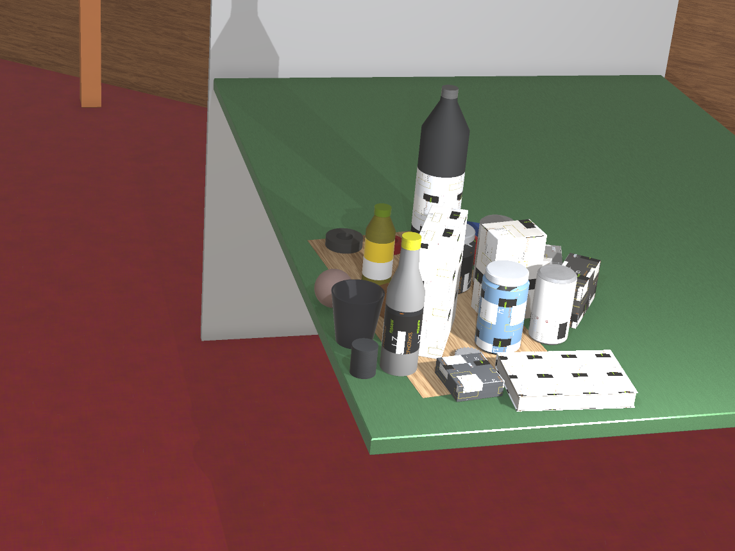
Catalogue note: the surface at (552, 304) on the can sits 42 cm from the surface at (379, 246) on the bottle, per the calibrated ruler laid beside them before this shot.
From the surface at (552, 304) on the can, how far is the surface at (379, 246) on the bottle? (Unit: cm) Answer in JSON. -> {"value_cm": 42}
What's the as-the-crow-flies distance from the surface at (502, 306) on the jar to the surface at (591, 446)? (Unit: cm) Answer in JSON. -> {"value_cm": 159}
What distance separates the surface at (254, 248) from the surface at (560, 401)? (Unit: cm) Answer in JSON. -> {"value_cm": 203}
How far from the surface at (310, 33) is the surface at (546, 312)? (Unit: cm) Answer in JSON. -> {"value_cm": 168}
